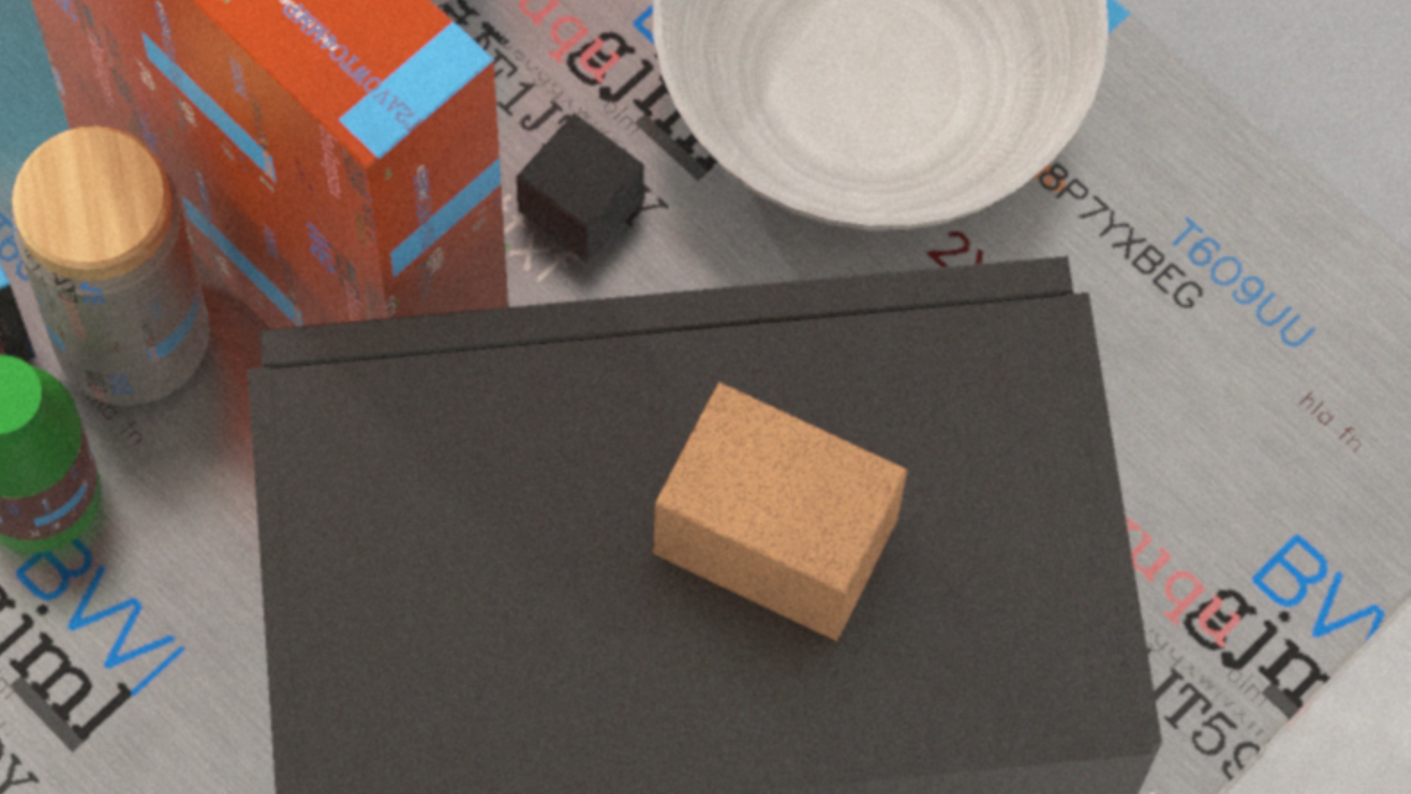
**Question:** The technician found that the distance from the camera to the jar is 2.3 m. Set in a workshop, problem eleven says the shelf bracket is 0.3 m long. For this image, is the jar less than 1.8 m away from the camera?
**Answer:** nope

